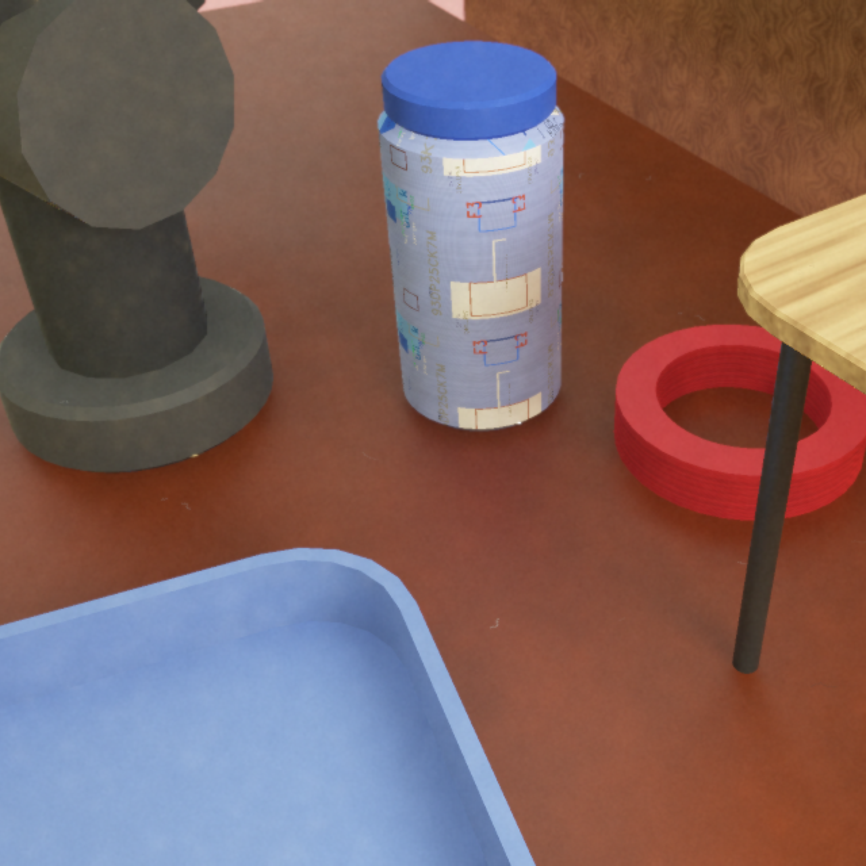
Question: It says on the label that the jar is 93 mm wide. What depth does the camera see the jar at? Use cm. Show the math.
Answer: True size ≈ 9.3 cm (given)
Edges: (389, 236), (562, 236)
Size in the image = 562 - 389 = 173 px
Focal length ≈ 1130 px
Depth = focal length × true size / size in the image = 1130 × 9.3 / 173 = 60.7 cm
